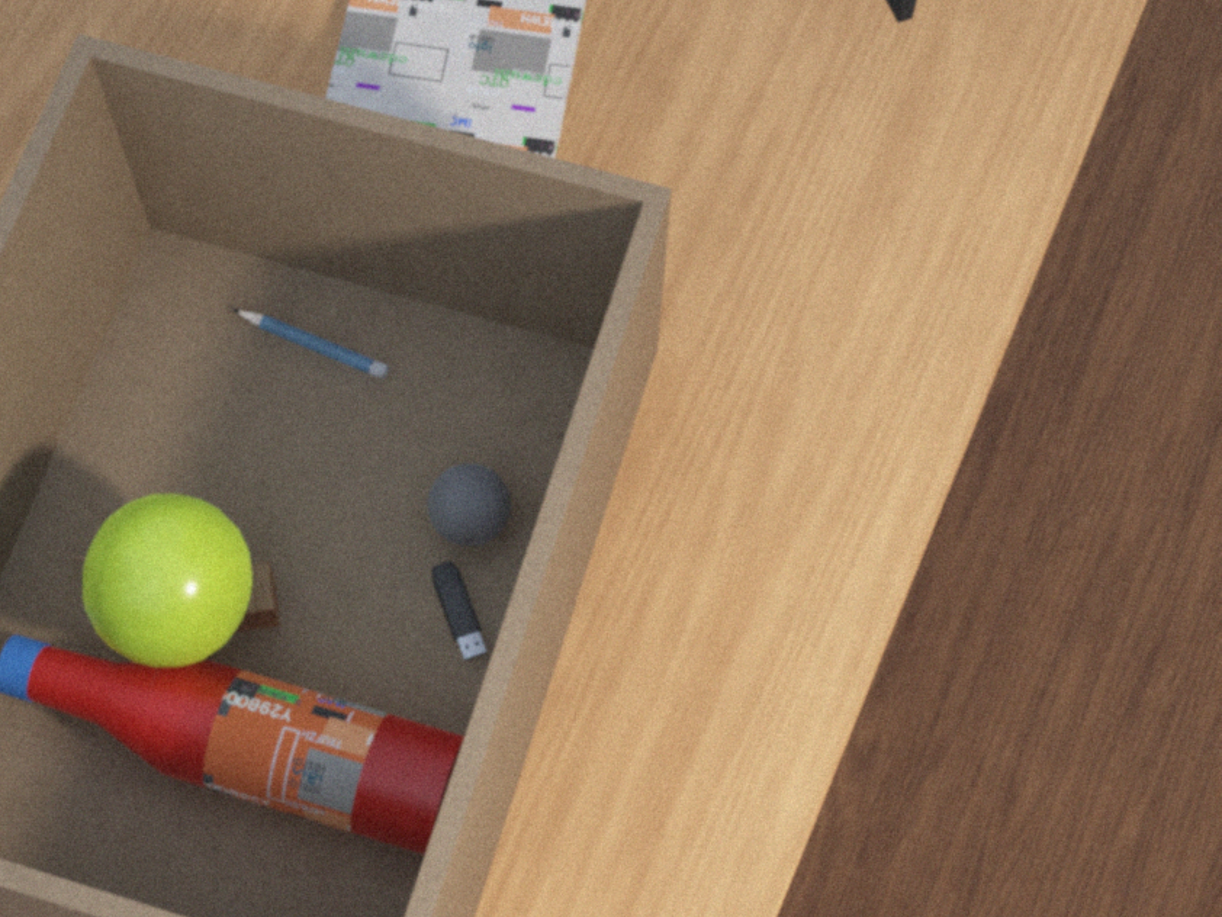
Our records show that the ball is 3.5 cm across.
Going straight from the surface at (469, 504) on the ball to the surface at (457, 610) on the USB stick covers 4.8 cm.
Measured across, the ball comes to 3.5 cm.
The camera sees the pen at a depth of 100.8 cm.
